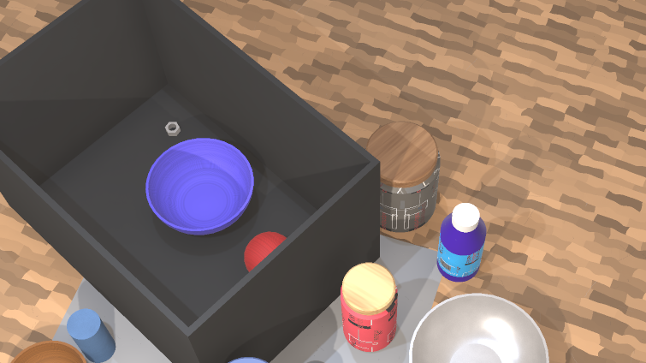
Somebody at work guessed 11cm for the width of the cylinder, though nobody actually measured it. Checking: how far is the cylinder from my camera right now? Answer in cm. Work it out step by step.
Real size ≈ 3.4 cm
Opposite edges: (77, 345), (105, 327)
Size in pixels = √((105 − 77)² + (345 − 327)²) = 33 px
Focal length ≈ 1020 px
Depth = focal length × real size / size in pixels = 1020 × 3.4 / 33 = 105.1 cm
